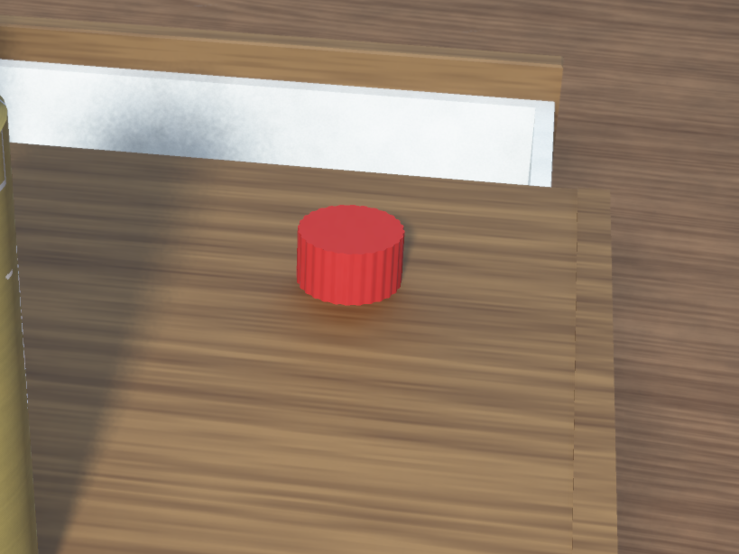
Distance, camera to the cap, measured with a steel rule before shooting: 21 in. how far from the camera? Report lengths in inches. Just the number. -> 21
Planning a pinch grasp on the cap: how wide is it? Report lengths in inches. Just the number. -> 1.3
